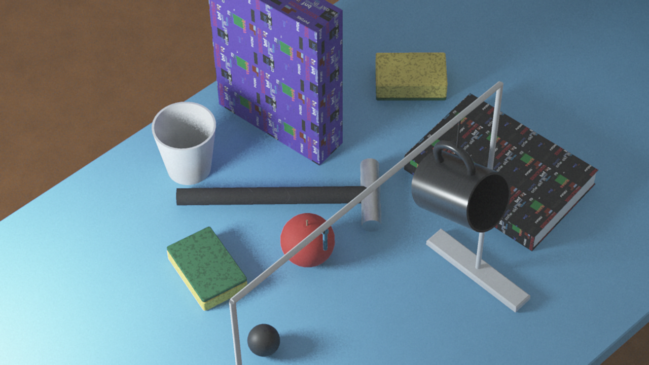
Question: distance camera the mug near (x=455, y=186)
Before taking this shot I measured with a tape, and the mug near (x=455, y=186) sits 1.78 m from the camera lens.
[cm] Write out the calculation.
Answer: Depth = 178.0 cm (from the question)
Answer: 178.0 cm
